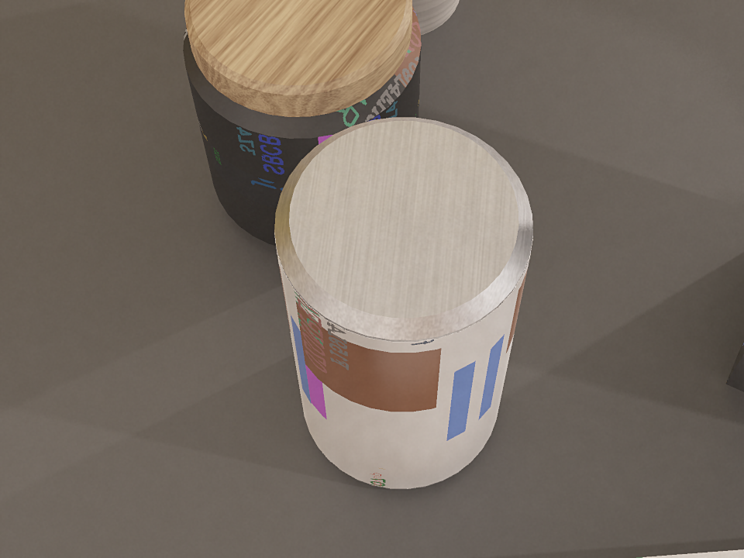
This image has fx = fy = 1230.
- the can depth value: 30 centimetres.
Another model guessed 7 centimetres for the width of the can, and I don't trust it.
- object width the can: 6 centimetres.
